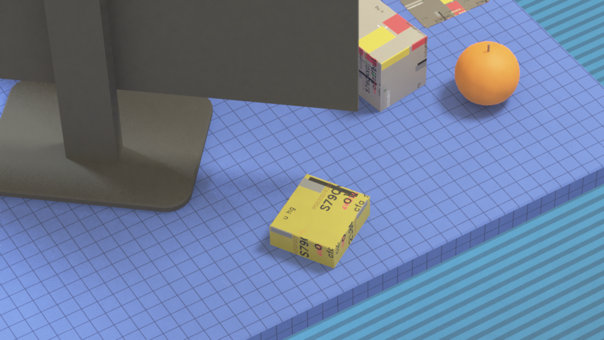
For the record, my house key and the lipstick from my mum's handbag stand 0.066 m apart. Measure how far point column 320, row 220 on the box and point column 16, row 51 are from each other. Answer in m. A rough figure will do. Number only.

0.3

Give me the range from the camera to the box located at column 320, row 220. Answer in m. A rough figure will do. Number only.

2.1

